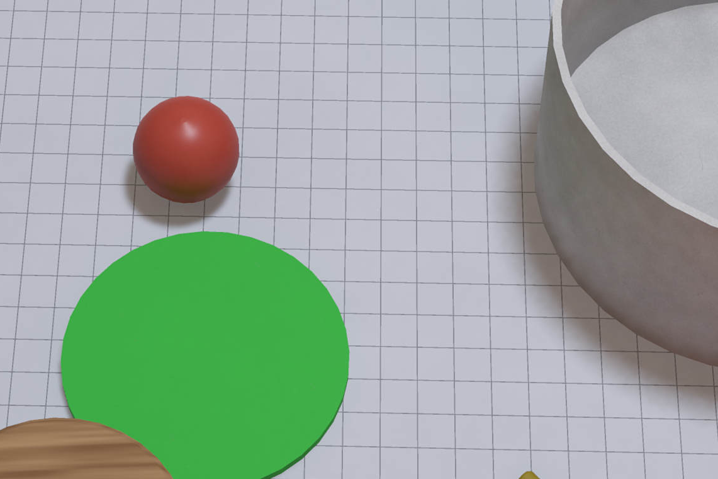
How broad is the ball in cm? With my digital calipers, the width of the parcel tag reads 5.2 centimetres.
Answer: 3.9
